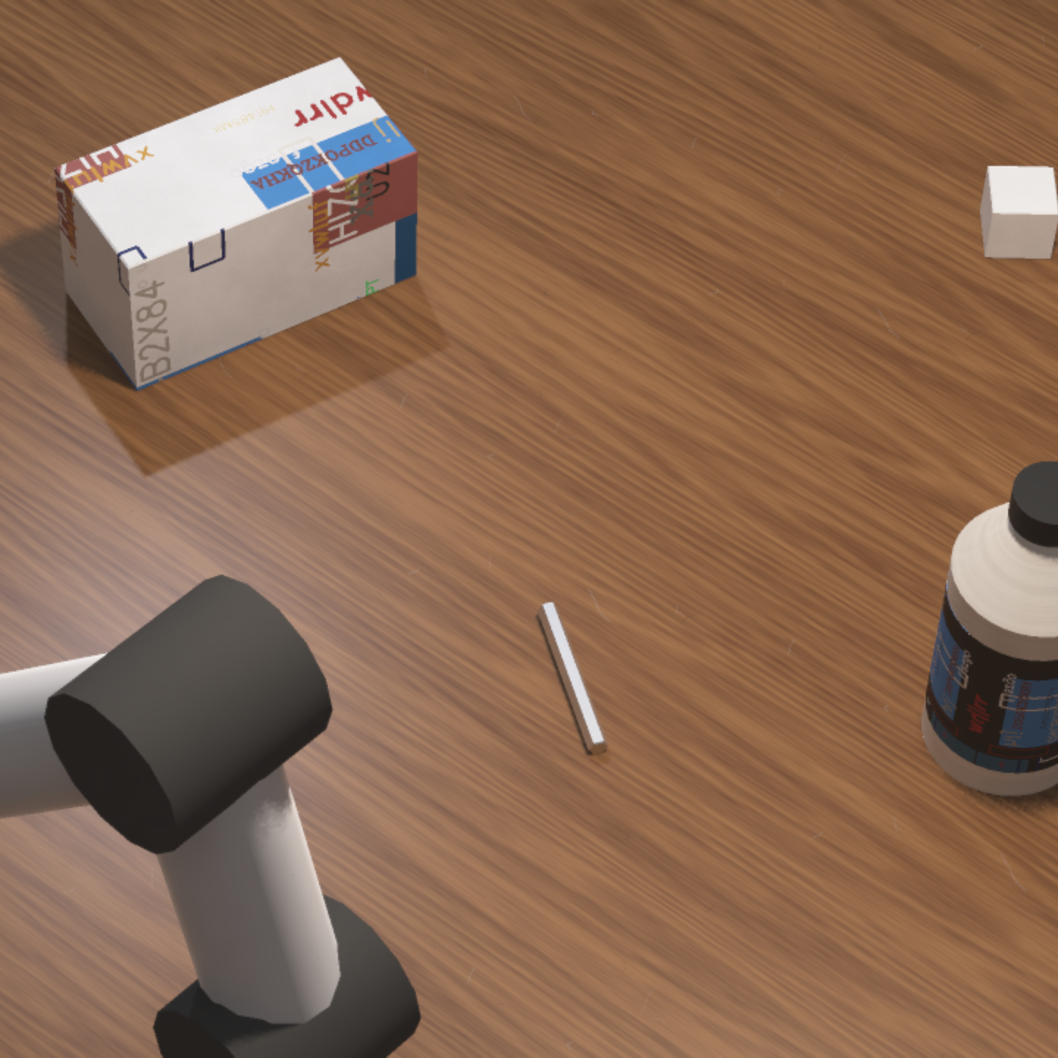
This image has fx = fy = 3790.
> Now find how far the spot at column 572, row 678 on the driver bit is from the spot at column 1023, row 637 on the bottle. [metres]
0.19
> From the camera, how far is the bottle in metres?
1.38
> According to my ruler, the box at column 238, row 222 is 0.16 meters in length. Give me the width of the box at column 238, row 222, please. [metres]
0.1
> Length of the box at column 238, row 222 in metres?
0.16
